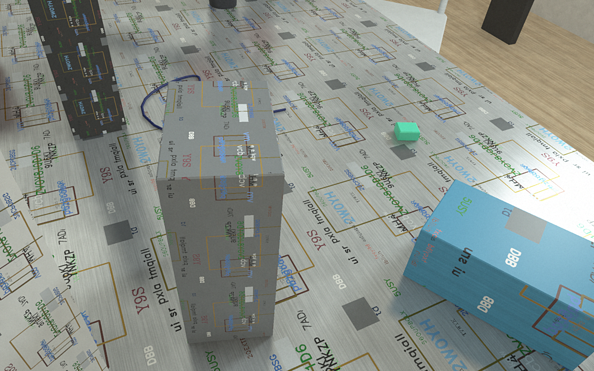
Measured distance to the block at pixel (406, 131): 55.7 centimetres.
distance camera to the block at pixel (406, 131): 55.7 centimetres.
